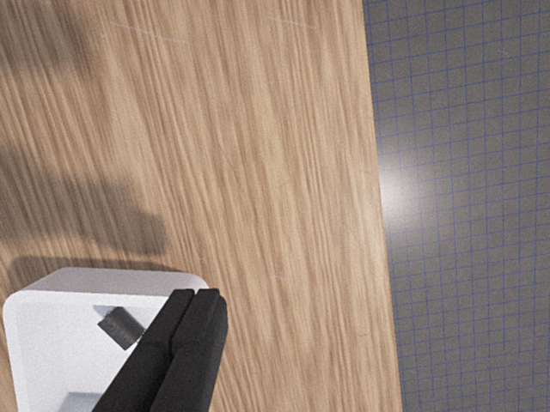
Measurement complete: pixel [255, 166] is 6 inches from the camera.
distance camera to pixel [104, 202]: 6.2 inches
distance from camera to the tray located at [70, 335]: 6.7 inches
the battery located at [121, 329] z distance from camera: 6.1 inches
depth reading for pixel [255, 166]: 6 inches
